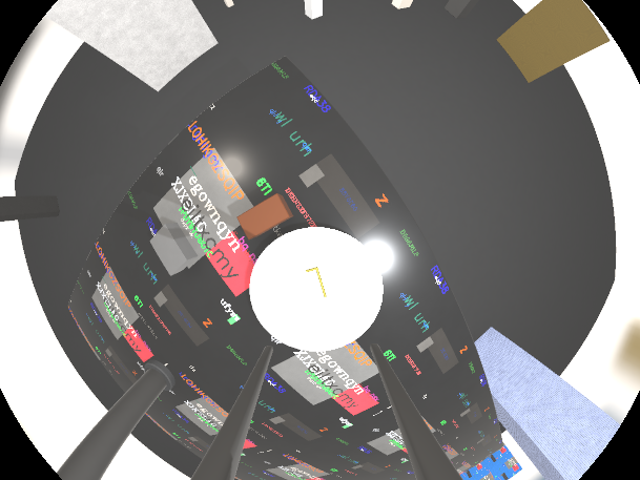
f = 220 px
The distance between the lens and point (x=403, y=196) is 1220 mm.
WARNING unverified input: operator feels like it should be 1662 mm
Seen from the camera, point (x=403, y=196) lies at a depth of 1220 mm.
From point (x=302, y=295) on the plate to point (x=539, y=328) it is 2748 mm.
